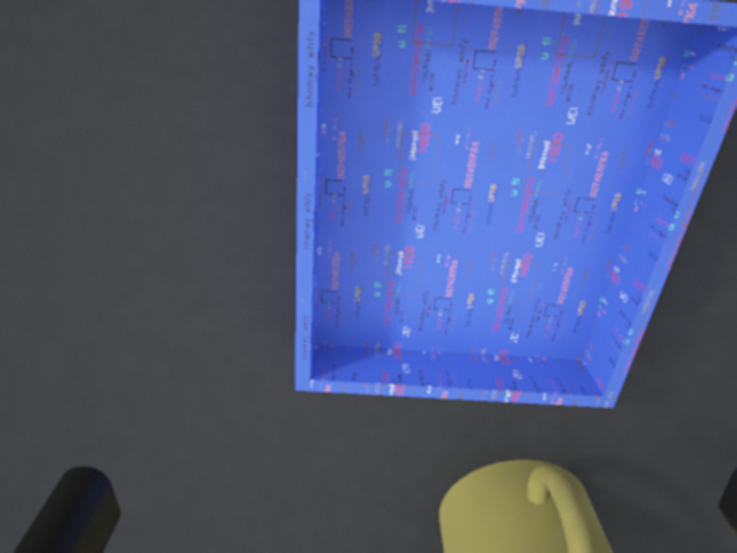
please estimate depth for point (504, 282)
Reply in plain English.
The camera is 9.1 inches from point (504, 282).
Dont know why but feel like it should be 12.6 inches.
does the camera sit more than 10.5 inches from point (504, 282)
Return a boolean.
false
